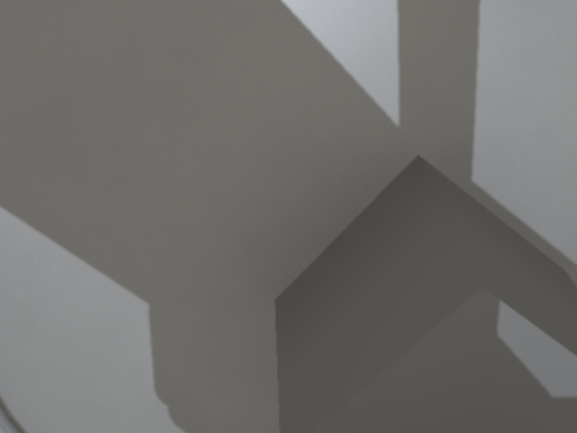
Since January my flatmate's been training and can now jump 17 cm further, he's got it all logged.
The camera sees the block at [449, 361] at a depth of 13.2 cm.
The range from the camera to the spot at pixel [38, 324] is 19.4 cm.
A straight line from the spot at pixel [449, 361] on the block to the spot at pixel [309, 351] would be 3.9 cm long.
